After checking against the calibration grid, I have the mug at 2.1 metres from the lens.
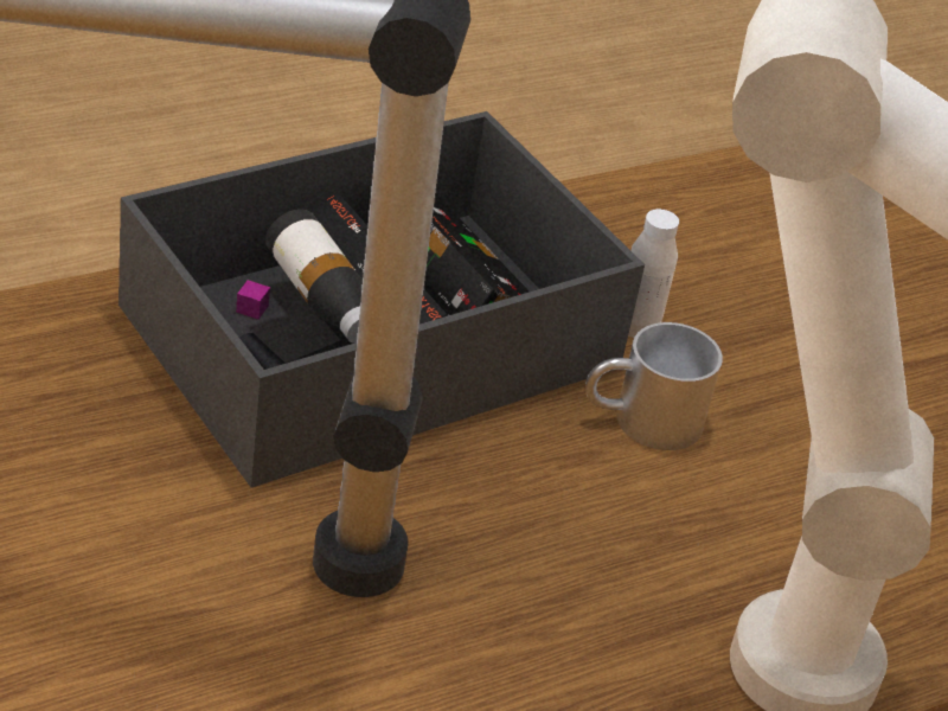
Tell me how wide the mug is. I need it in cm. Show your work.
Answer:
Distance = 210.0 cm (from the question)
Edges: (622, 430), (707, 335)
Span in pixels = √((707 - 622)² + (430 - 335)²) = 127 px
Focal length ≈ 1940 px
Real span = distance × span in pixels / focal length = 210.0 × 127 / 1940 = 13.7 cm
